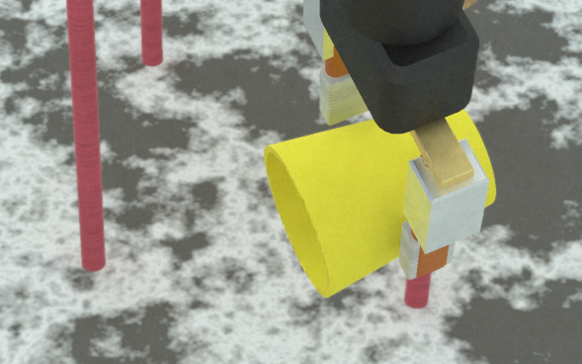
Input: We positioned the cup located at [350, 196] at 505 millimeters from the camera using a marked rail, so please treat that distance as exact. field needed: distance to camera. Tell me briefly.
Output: The range from the camera to the cup located at [350, 196] is 505 millimeters.
